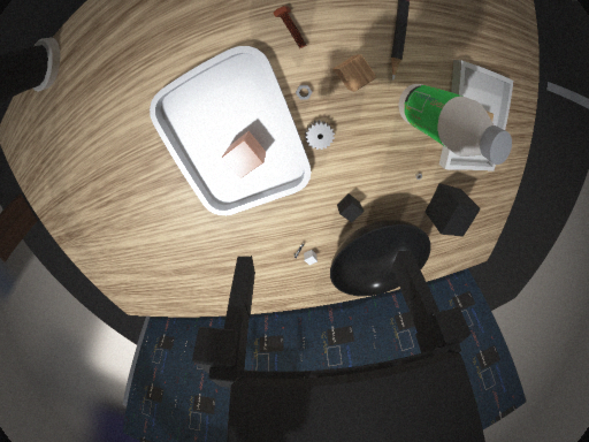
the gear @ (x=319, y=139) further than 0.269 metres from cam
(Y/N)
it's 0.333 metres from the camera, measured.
Y
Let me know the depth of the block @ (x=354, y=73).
0.251 metres
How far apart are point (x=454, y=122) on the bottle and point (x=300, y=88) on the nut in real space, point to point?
0.216 metres
